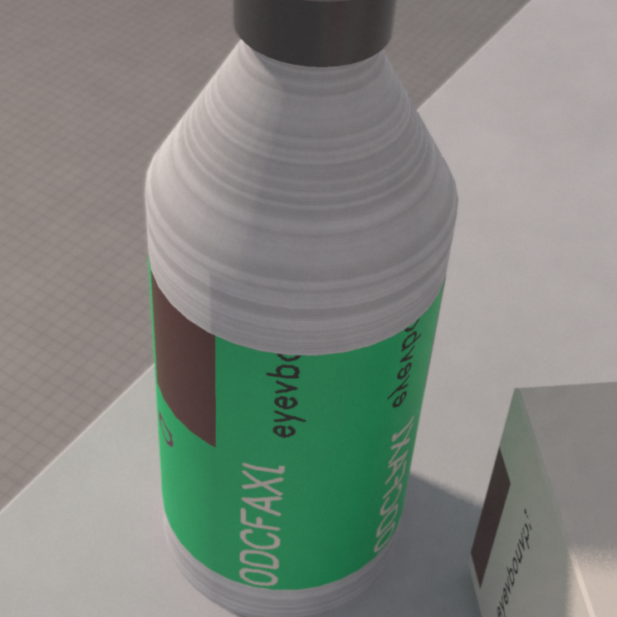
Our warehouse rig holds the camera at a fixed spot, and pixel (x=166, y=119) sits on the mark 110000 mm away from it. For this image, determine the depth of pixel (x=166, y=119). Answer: That 110000 mm doesn't fit this picture. I'd estimate 1862 mm.
